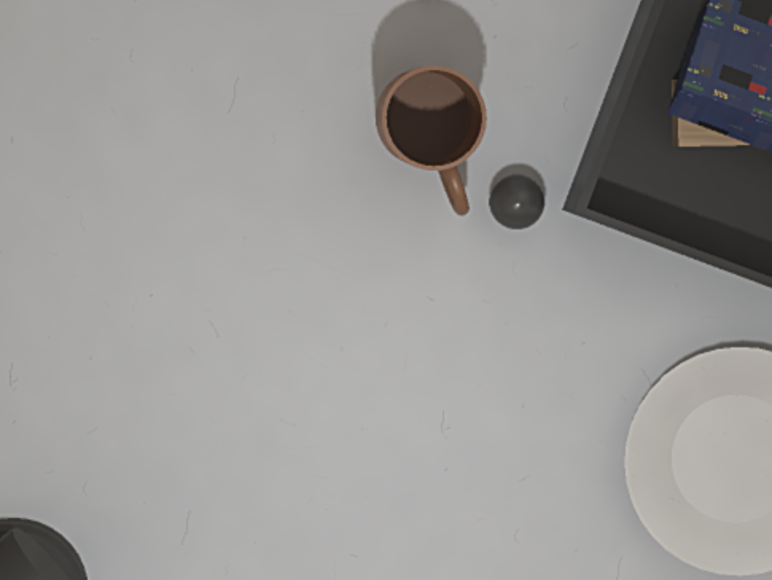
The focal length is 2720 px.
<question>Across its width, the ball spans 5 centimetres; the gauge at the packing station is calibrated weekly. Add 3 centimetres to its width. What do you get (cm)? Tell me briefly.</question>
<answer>That comes to 8 centimetres.</answer>
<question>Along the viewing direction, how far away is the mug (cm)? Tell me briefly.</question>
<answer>In camera coordinates, the mug has a depth of 256 centimetres.</answer>
